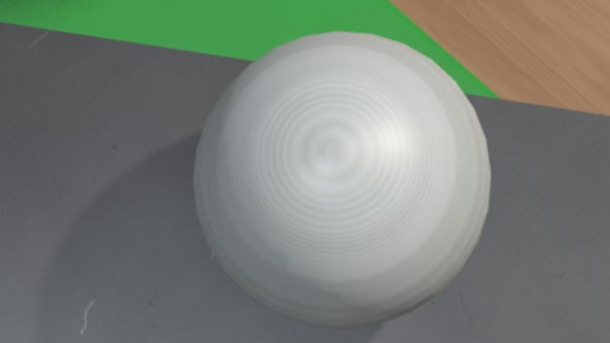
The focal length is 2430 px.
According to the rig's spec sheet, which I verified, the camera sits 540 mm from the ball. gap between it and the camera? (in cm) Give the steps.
Distance = 54.0 cm (your figure)
There's nothing to calculate: the depth is 54.0 cm.
